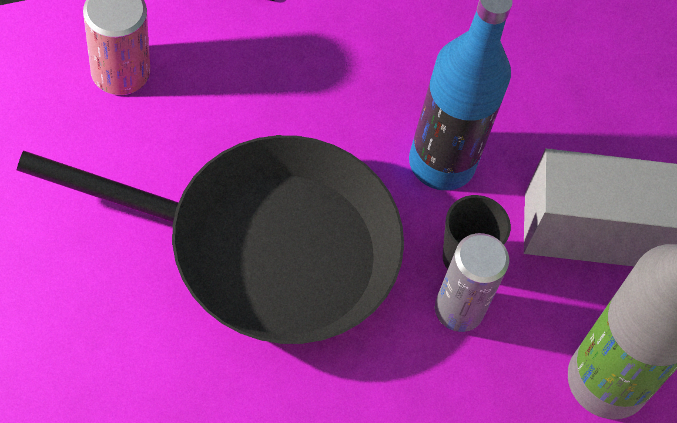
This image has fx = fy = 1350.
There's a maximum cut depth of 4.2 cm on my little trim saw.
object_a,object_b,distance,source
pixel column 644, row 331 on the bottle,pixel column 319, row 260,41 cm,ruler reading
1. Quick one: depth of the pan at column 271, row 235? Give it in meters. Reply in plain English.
The camera is 1.57 m from the pan at column 271, row 235.
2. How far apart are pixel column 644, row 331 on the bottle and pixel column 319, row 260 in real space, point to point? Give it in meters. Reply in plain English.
That's given as 0.41 m.
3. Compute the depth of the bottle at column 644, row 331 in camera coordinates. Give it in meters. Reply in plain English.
The depth is 1.32 m.
